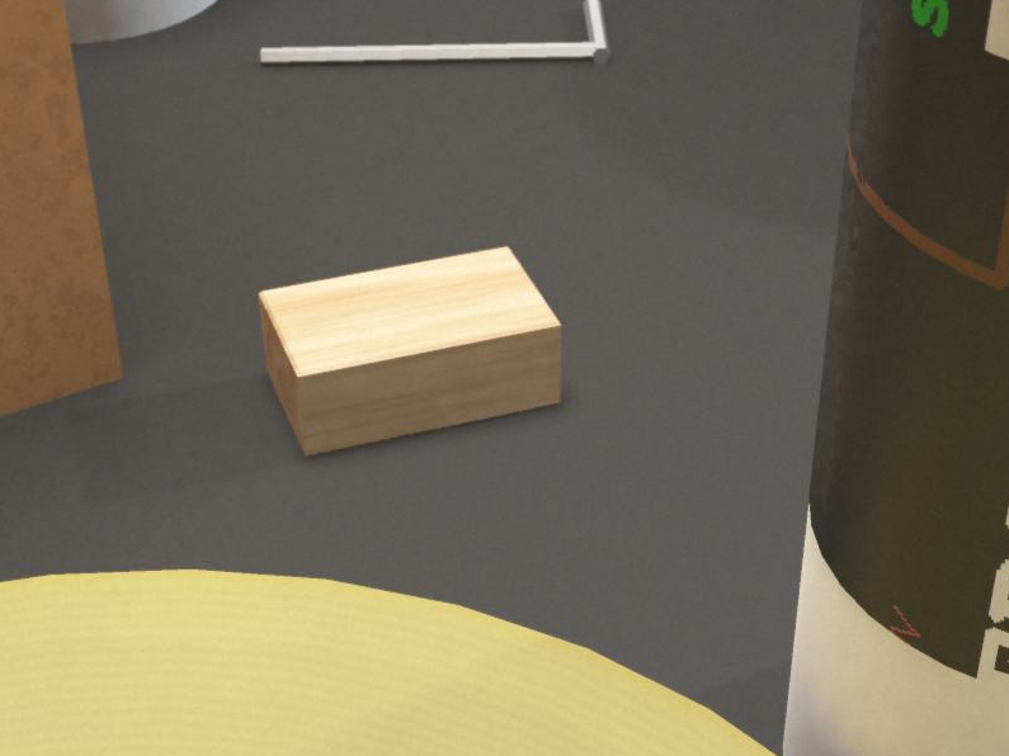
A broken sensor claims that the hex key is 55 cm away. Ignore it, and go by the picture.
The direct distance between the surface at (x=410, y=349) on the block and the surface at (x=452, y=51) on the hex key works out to 13 cm.
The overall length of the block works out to 5 cm.
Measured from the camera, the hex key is 39 cm away.
